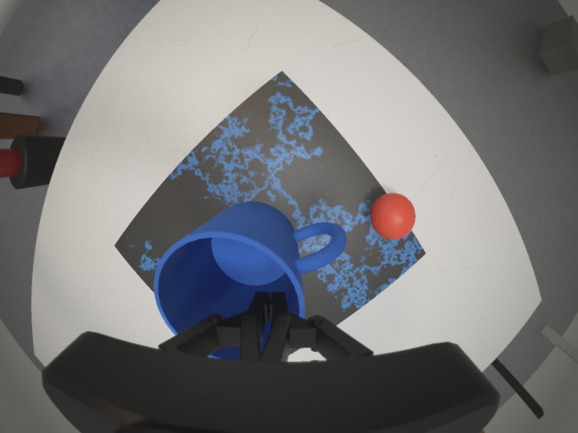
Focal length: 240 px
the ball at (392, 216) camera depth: 182mm
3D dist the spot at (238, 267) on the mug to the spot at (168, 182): 113mm
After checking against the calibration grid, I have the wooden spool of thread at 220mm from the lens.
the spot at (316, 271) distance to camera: 234mm
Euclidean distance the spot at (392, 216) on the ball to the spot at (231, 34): 236mm
